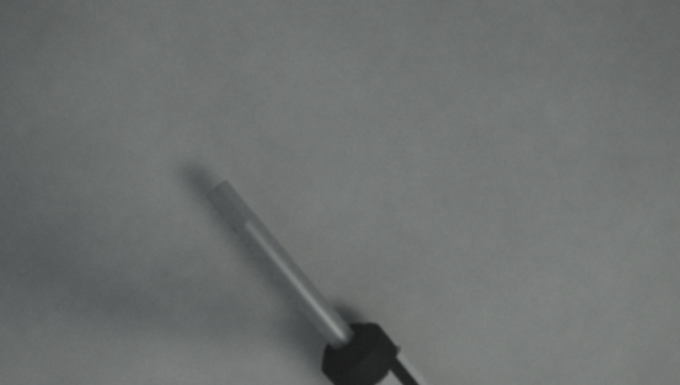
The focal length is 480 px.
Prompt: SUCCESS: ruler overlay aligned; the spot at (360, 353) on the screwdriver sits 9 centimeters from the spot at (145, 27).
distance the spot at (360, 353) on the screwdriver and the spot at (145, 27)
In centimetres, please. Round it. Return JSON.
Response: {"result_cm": 9}

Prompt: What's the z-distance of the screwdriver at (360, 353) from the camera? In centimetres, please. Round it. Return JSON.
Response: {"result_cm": 10}

